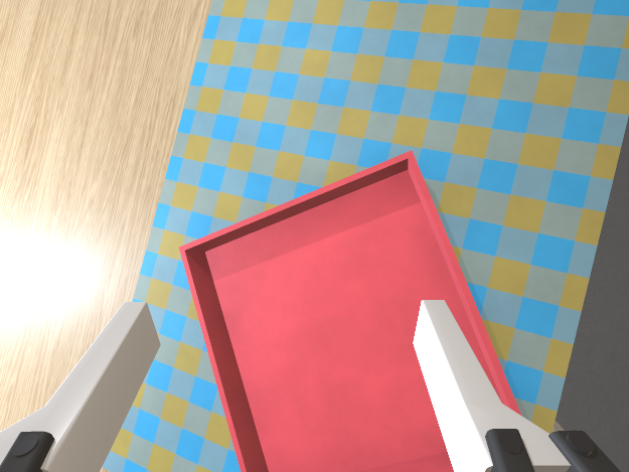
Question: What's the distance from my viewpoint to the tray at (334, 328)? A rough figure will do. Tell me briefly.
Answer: Close to 14 inches.

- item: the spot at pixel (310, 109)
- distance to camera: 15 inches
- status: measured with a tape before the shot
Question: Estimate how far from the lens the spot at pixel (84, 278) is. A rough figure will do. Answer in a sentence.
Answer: The depth is 17 inches.

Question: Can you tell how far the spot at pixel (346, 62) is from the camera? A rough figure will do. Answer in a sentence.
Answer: It's 15 inches away.

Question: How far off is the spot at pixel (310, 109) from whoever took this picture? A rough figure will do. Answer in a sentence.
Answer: I'll go with the given 15 inches.

